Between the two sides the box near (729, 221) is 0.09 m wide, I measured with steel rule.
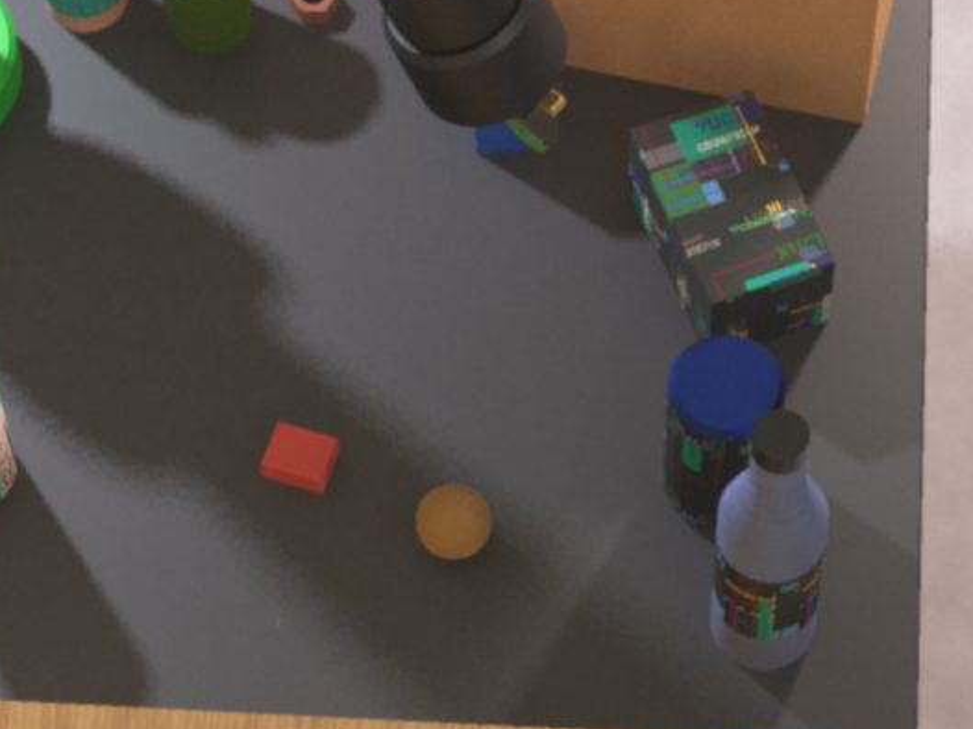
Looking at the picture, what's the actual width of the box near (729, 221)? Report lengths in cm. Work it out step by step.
Real span = 9.0 cm (from the question)
There's nothing to calculate: the width is 9.0 cm.
